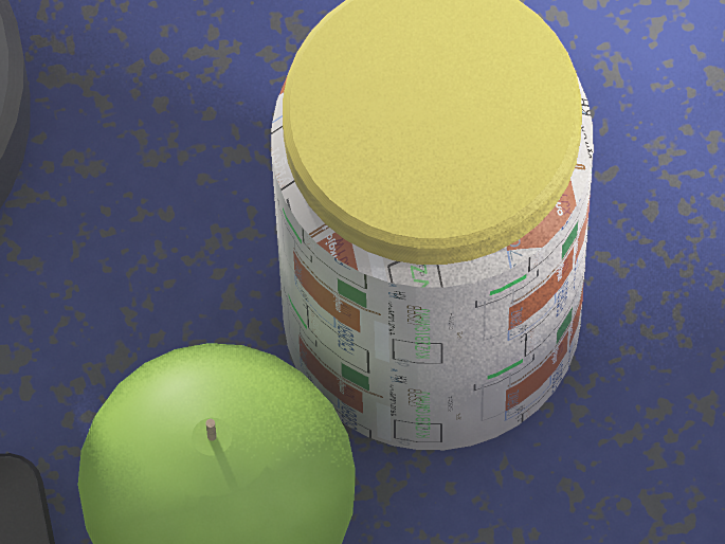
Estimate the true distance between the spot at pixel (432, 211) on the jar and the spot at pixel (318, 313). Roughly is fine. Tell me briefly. Straight line: 8 centimeters.
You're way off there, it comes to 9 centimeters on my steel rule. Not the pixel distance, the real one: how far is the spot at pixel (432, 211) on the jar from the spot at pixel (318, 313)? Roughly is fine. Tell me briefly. Straight line: 9 centimeters.
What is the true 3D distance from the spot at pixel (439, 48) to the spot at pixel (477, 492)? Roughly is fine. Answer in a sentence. It comes to 19 centimeters.
